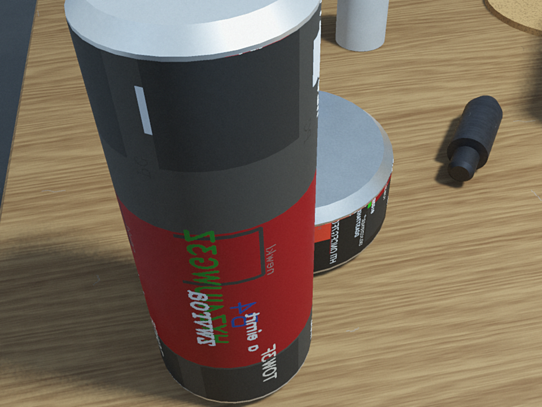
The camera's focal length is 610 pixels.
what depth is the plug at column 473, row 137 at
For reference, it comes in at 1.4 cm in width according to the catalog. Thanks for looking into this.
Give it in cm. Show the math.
Physical size = 1.4 cm (given)
Edges: (455, 130), (491, 146)
Apparent size = √((491 − 455)² + (146 − 130)²) = 39 px
Distance from the camera = focal length × physical size ÷ apparent size = 610 × 1.4 ÷ 39 = 21.9 cm
